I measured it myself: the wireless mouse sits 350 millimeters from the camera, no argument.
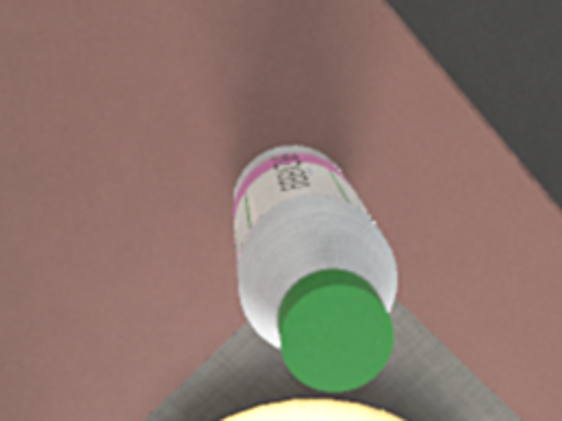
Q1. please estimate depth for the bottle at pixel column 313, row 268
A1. 232 millimeters

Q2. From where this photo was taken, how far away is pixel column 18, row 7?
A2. 323 millimeters

